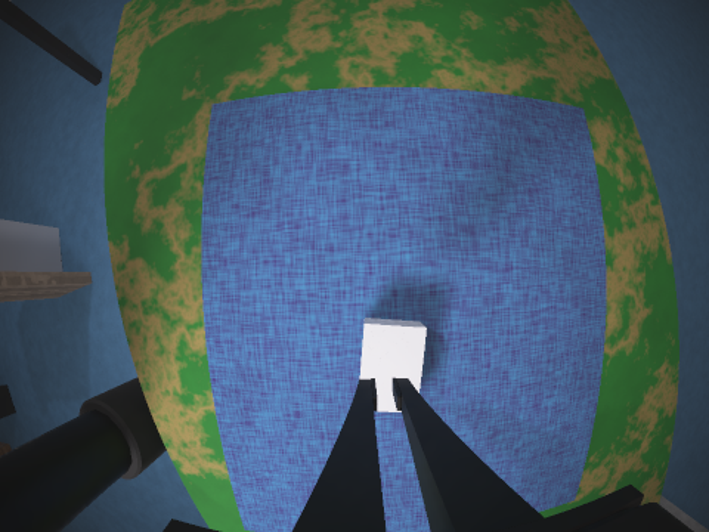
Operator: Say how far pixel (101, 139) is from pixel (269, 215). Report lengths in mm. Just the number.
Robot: 1475
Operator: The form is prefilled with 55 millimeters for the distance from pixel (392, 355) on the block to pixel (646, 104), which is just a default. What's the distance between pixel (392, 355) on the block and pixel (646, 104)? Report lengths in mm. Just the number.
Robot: 1822
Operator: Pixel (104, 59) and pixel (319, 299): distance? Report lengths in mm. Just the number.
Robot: 1916
